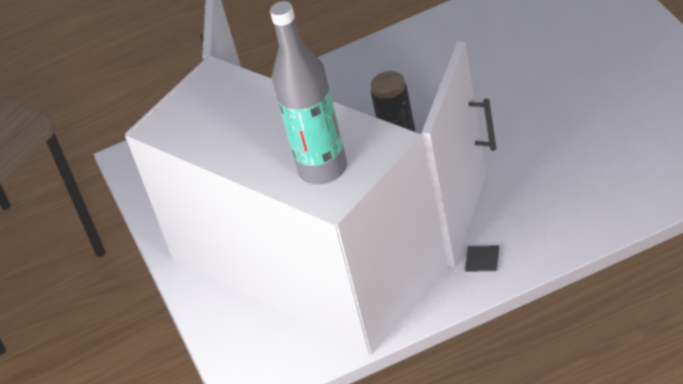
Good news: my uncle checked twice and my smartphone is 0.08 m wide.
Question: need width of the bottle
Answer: 0.07 m.

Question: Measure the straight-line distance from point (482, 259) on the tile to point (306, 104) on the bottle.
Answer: 0.5 m.

